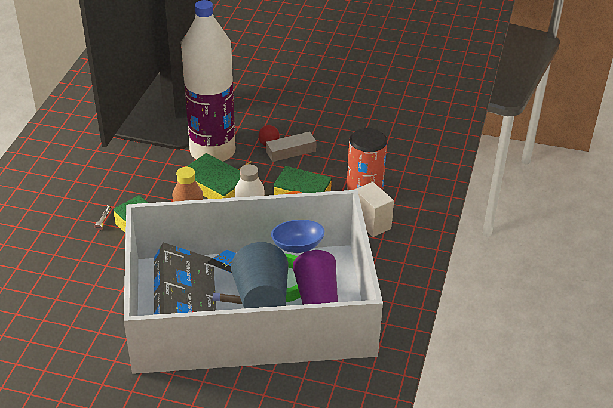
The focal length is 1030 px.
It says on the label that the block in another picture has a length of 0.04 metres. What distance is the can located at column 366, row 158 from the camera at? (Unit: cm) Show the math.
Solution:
Actual size ≈ 9.7 cm
Endpoints: (365, 183), (368, 128)
Size in pixels = √((368 − 365)² + (183 − 128)²) = 55 px
Depth = focal length × actual size / size in pixels = 1030 × 9.7 / 55 = 181.7 cm
